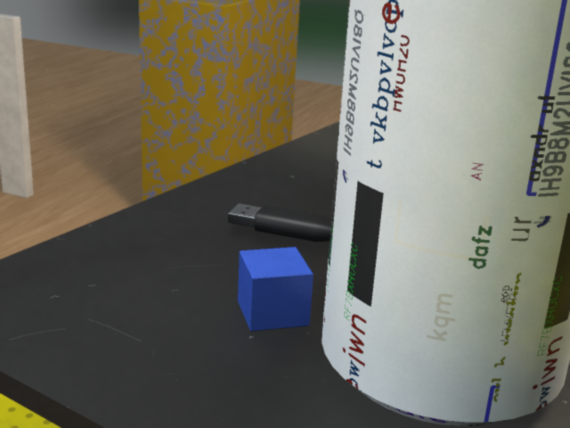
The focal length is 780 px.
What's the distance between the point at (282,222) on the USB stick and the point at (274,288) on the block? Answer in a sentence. It's about 2.9 inches.
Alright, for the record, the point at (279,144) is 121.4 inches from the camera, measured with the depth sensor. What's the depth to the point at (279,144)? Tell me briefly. 121.4 inches.
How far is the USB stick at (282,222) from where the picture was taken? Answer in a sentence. The camera is 12.6 inches from the USB stick at (282,222).
